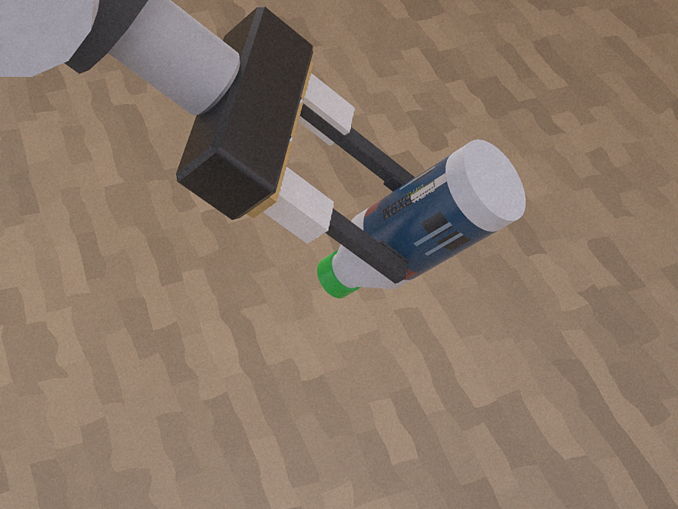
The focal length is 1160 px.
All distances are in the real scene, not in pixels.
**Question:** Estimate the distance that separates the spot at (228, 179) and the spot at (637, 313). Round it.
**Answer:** around 1.77 m

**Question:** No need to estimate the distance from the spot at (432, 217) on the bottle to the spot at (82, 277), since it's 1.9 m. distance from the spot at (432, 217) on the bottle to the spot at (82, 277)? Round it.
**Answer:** 1.9 m

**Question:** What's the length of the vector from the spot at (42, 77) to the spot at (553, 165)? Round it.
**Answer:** around 1.36 m

